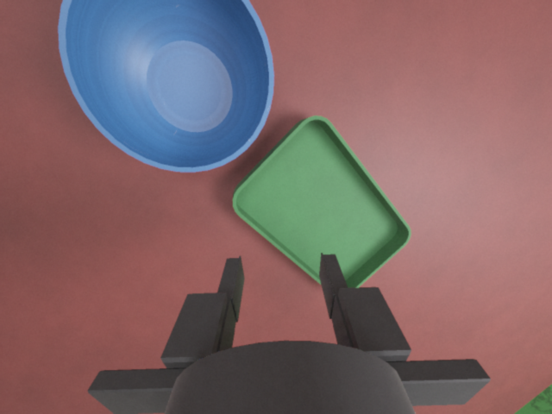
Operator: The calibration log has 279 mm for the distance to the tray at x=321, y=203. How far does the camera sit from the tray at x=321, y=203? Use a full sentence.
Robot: Relative to the camera, the tray at x=321, y=203 sits at a depth of 279 mm.
